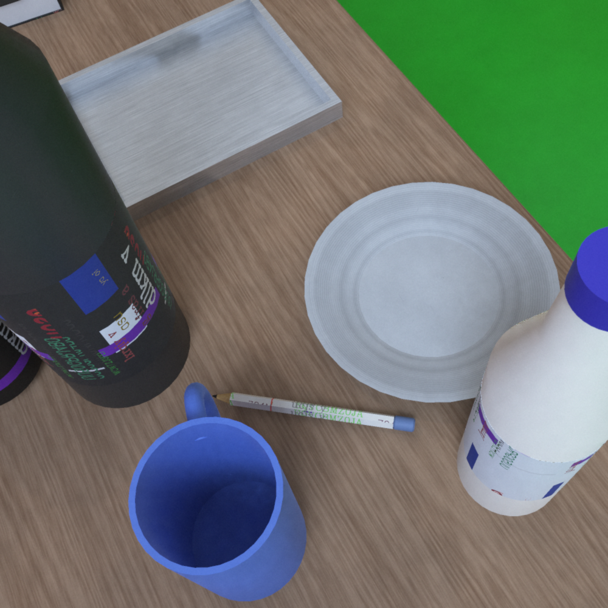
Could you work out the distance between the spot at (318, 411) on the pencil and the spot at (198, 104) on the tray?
28.4cm

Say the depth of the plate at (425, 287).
47.9cm

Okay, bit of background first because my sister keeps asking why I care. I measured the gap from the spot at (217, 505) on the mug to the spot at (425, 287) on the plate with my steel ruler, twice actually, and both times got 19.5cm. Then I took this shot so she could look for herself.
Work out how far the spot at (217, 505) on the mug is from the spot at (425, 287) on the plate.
19.5cm

